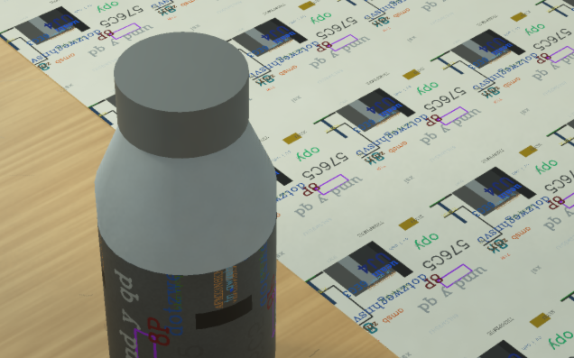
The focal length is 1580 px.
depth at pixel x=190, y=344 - 0.379 m
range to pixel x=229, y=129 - 0.35 m
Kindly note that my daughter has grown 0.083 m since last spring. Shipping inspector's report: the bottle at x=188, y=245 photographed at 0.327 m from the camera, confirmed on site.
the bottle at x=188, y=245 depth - 0.327 m
